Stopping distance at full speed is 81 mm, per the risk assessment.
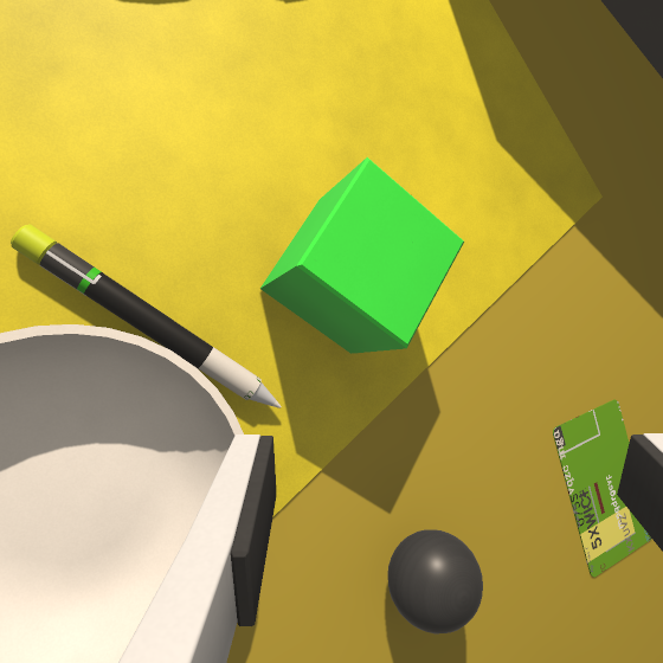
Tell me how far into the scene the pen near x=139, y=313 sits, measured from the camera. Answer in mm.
184 mm

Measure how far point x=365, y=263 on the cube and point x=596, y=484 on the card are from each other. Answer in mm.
204 mm

